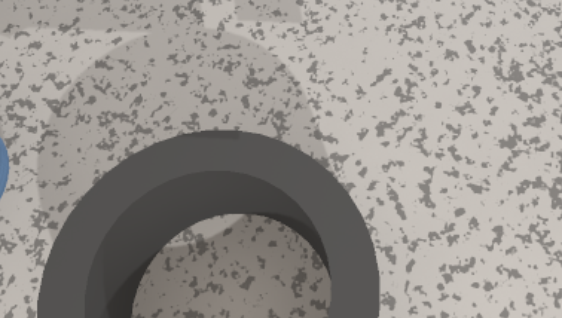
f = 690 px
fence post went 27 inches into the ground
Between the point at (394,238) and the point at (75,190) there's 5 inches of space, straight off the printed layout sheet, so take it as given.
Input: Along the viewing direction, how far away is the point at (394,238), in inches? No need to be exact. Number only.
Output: 10
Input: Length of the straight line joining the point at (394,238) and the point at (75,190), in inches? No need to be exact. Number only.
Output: 5
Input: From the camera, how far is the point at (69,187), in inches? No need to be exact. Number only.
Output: 11
